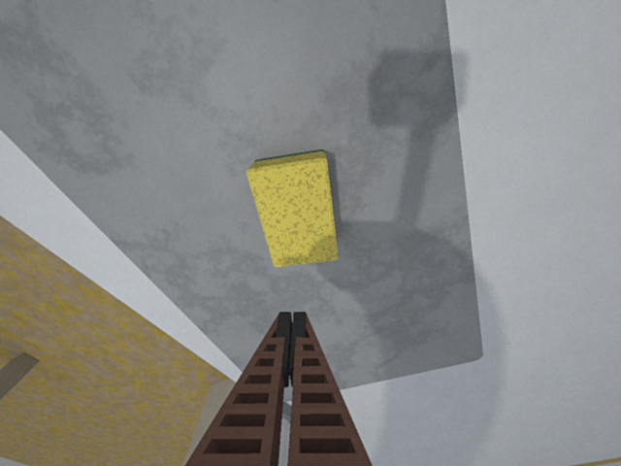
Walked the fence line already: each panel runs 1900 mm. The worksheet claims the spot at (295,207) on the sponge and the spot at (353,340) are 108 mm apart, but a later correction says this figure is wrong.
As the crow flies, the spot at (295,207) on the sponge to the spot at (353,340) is 219 mm.
